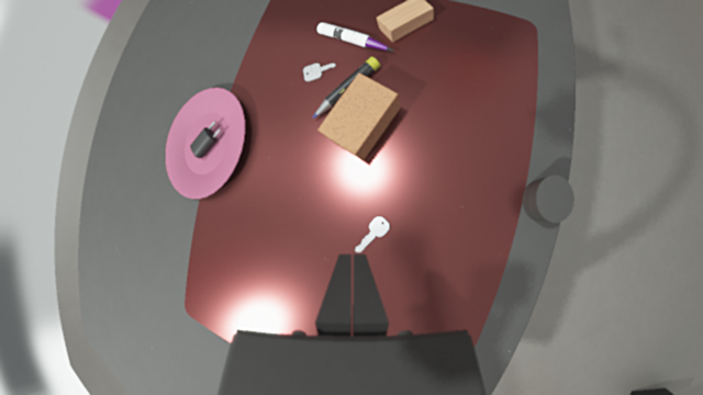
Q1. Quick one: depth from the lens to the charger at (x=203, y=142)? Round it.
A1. 36 cm

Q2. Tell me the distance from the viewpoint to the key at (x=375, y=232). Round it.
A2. 32 cm

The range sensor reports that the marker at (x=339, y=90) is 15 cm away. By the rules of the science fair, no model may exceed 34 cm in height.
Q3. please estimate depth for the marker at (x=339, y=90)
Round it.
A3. 15 cm

